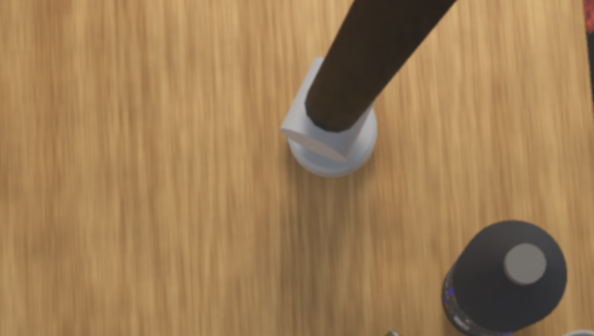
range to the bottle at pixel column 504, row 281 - 100 cm
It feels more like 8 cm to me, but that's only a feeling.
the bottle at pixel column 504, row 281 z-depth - 100 cm
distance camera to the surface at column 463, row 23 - 133 cm
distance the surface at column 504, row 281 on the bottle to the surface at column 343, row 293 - 31 cm
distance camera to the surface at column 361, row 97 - 99 cm
